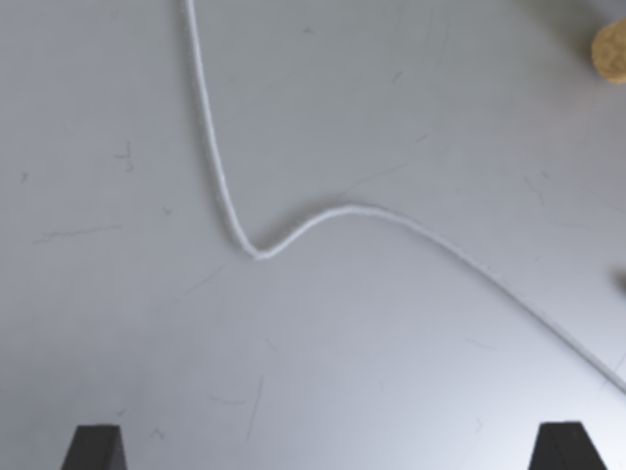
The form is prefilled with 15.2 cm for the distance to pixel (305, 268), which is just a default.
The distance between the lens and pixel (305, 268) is 24.4 cm.
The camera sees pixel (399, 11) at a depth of 26.4 cm.
